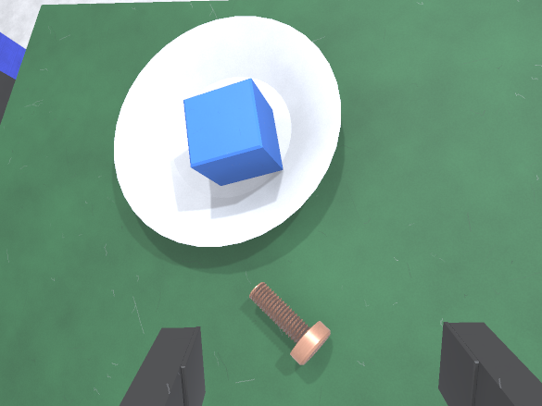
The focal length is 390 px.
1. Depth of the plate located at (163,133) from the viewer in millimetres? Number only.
263
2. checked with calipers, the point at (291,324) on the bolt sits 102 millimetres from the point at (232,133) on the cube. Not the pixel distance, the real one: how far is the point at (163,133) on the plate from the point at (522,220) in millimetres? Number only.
215
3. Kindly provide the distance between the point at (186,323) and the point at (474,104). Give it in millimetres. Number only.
206
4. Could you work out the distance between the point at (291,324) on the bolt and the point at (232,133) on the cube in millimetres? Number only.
102
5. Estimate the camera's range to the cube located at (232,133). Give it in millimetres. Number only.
201
